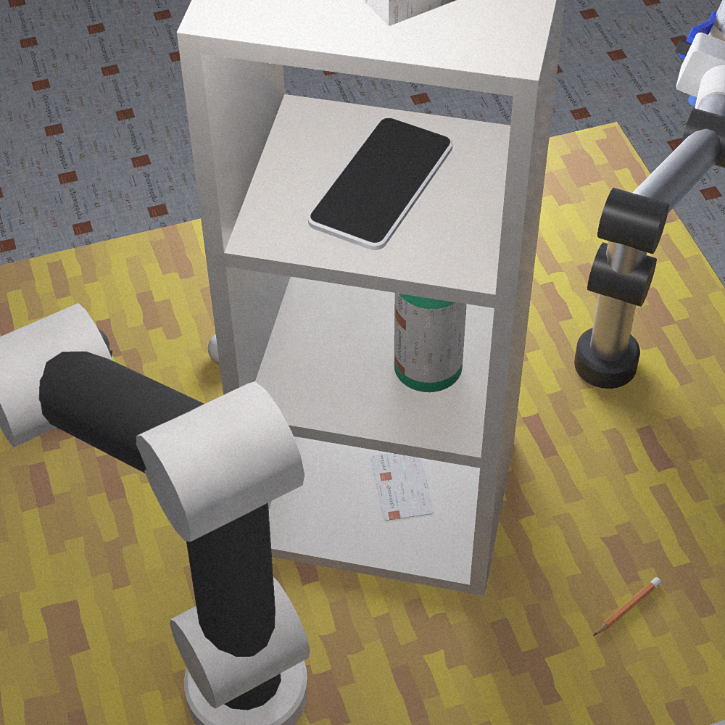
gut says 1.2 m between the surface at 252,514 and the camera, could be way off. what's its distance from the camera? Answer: Measured from the camera, the surface at 252,514 is 1.185 m away.
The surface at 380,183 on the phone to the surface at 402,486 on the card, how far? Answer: The direct distance between the surface at 380,183 on the phone and the surface at 402,486 on the card works out to 0.453 m.
